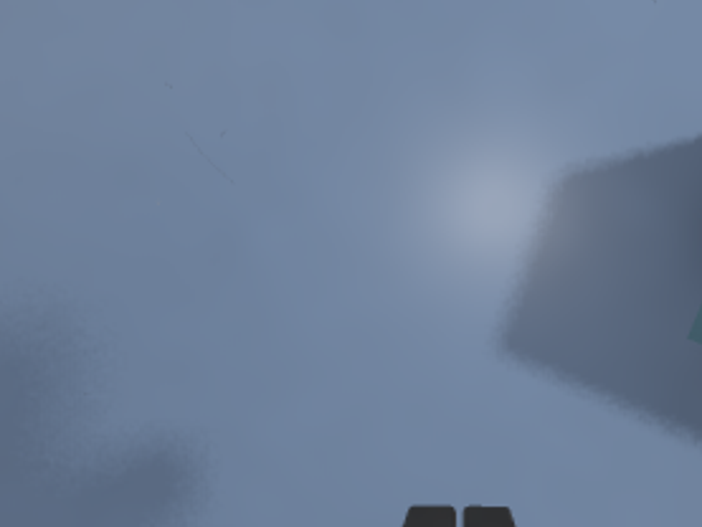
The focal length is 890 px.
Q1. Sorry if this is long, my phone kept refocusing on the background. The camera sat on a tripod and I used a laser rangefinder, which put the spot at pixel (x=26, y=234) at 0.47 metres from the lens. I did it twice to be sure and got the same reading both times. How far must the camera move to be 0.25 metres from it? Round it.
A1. That comes to 0.22 metres.

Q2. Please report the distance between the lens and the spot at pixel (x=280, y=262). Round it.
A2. It's 0.4 metres away.

